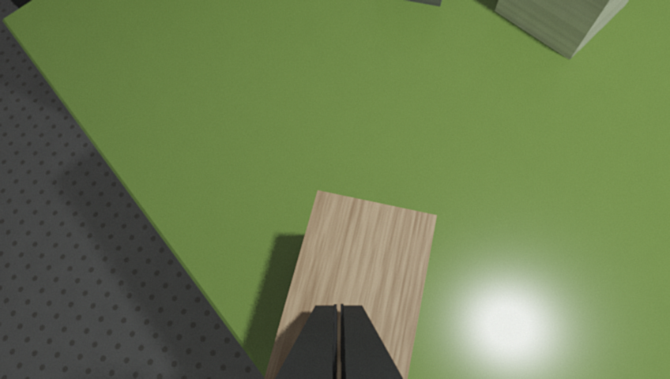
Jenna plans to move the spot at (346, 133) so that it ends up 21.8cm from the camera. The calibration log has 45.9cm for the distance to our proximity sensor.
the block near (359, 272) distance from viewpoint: 15cm
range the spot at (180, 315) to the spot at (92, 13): 79.2cm
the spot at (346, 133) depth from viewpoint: 24.7cm
